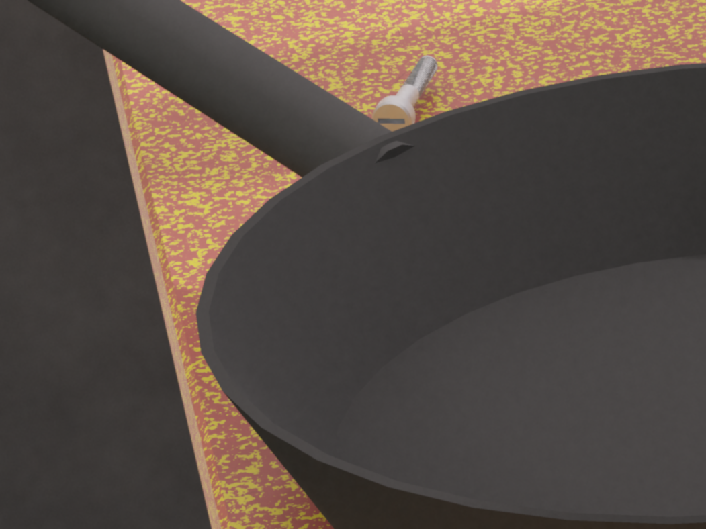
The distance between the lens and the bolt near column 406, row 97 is 110.3 centimetres.
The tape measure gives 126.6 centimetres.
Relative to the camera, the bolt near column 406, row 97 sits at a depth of 126.6 centimetres.
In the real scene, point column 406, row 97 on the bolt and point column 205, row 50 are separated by 11 centimetres, point to point.
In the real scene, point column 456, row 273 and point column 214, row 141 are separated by 16.6 centimetres, point to point.
